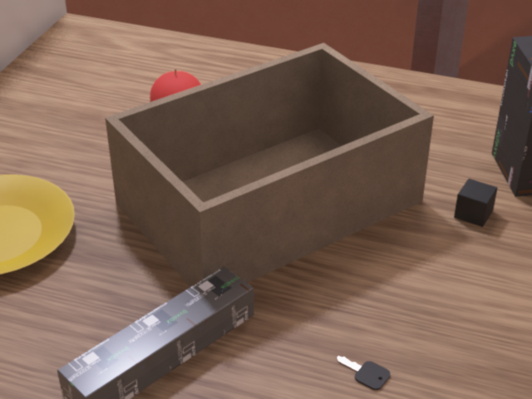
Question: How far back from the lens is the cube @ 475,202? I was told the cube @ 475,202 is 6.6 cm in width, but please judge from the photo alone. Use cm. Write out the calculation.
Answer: Real size ≈ 4.4 cm
Edge pixels: (457, 196), (493, 208)
Apparent size = √((493 - 457)² + (208 - 196)²) = 38 px
Focal length ≈ 930 px
Depth = focal length · real size / apparent size = 930 · 4.4 / 38 = 107.7 cm
